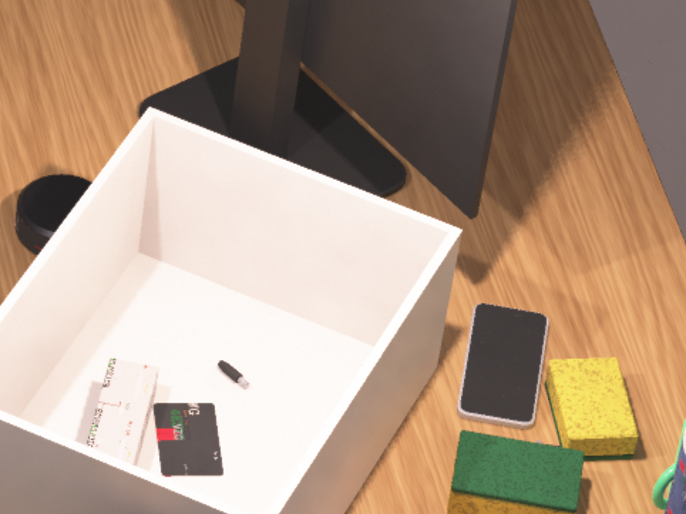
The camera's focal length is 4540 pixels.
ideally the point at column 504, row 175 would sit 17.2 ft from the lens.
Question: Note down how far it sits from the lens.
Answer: 13.8 ft

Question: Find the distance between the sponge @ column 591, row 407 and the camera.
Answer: 13 ft

